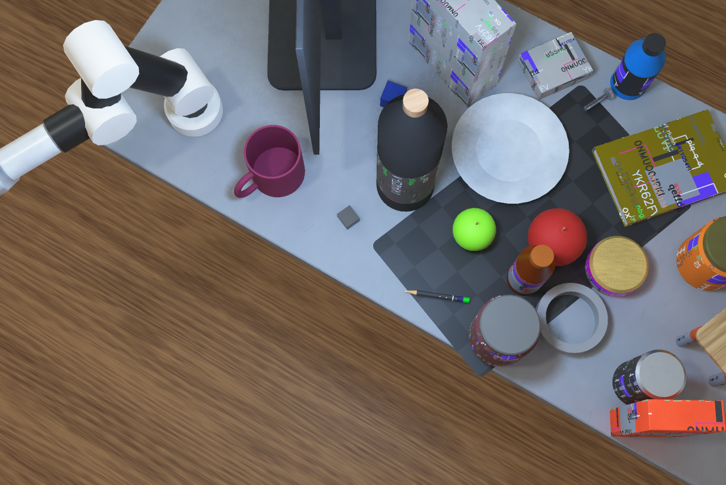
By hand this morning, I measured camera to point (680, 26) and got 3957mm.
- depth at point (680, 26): 3957mm
